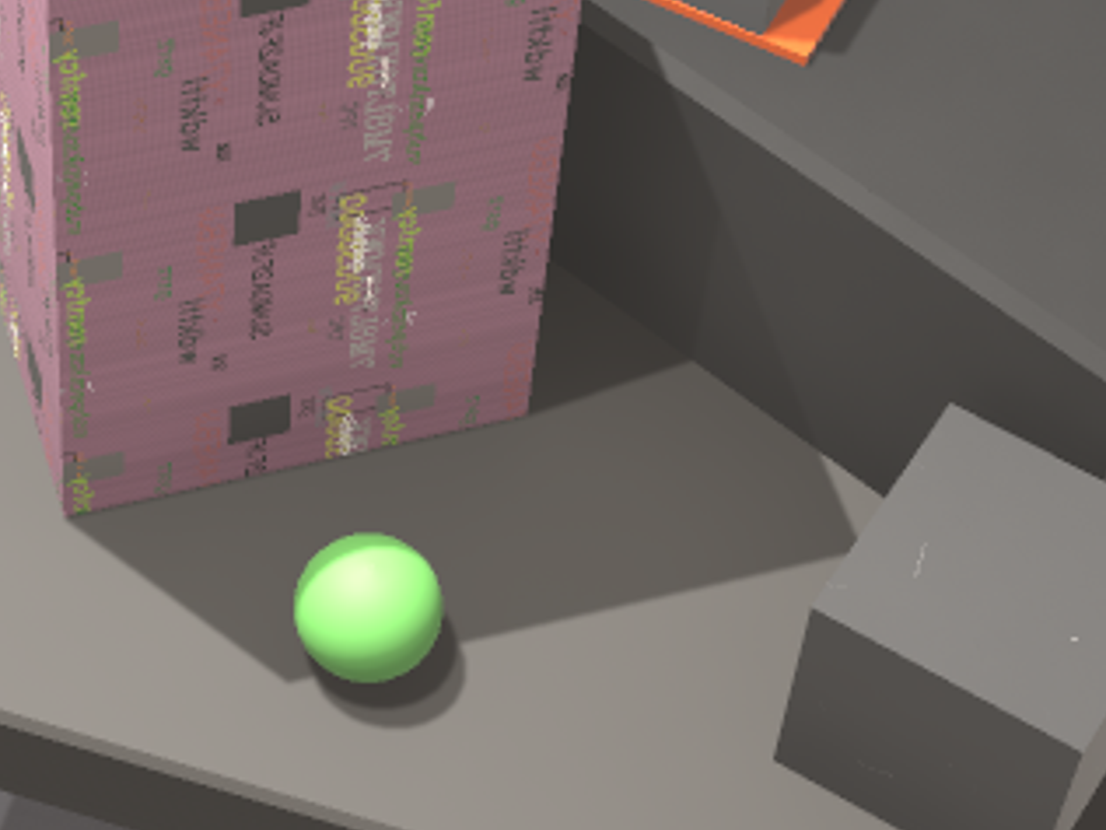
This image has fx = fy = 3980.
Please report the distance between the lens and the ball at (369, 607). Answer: 30 inches
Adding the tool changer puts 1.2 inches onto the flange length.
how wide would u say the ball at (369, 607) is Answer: 1 inch
